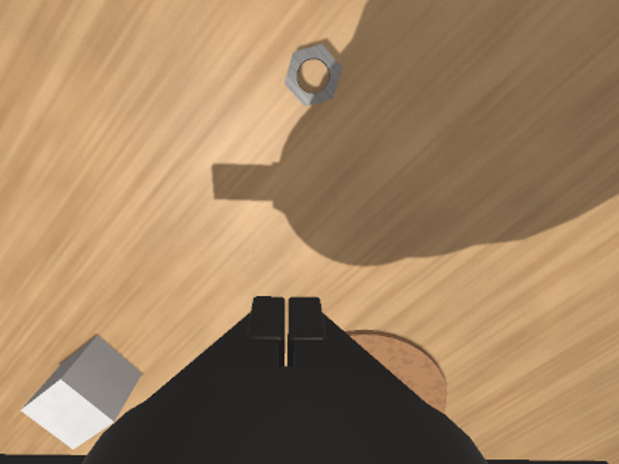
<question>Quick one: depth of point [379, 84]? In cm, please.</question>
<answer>15.3</answer>
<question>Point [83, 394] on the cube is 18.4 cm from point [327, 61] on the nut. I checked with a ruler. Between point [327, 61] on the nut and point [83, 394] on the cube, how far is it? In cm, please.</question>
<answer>18.4</answer>
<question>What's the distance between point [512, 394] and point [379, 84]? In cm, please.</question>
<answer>17.7</answer>
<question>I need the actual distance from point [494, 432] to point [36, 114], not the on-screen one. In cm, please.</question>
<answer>28.5</answer>
